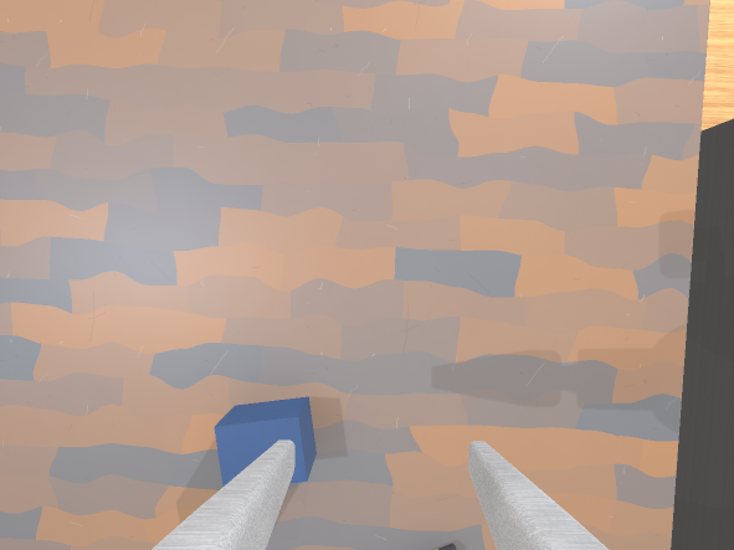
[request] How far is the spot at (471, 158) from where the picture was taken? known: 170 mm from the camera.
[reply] Depth: 170 mm.
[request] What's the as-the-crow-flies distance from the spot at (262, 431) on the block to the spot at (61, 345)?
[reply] It comes to 102 mm.
